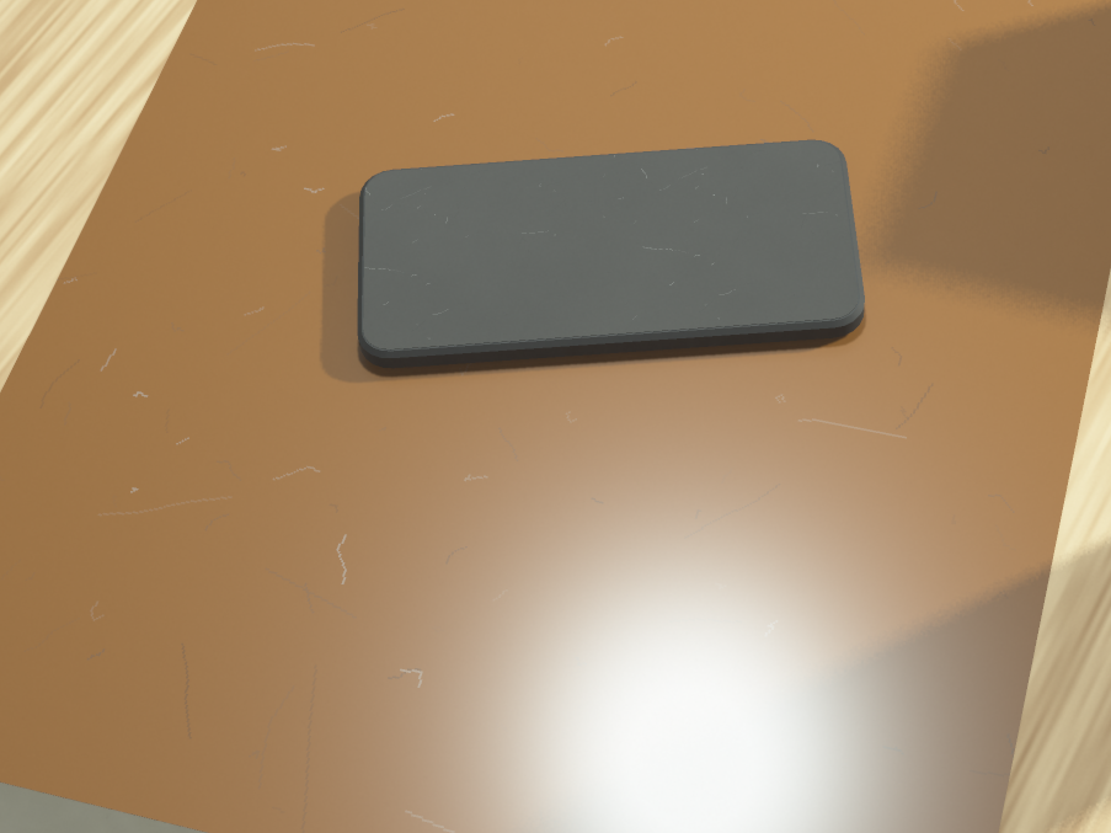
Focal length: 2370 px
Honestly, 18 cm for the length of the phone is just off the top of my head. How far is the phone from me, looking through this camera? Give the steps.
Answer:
Actual size ≈ 14.9 cm
Endpoints: (359, 271), (856, 236)
Size in pixels = √((856 - 359)² + (271 - 236)²) = 498 px
Depth = focal length × actual size / size in pixels = 2370 × 14.9 / 498 = 70.9 cm
